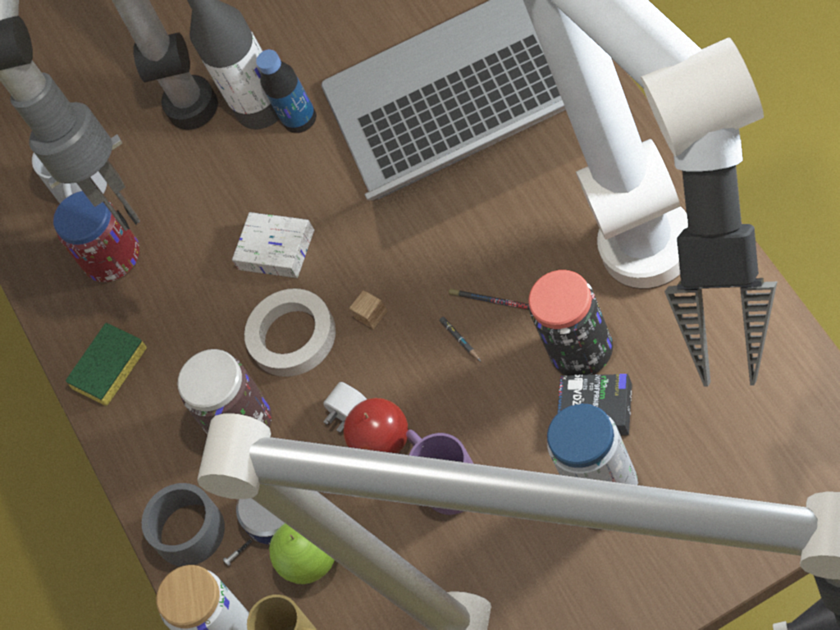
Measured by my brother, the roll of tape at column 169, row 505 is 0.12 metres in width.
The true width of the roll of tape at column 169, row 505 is 0.12 metres.
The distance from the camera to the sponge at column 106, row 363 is 3.98 metres.
